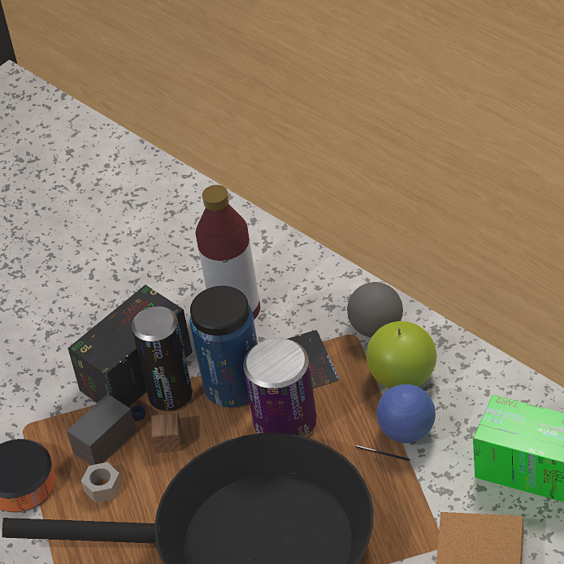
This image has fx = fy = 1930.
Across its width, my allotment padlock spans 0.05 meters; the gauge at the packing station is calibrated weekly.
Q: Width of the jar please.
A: 0.07 meters
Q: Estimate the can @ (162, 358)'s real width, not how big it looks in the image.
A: 0.05 meters
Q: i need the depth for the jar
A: 2.19 meters
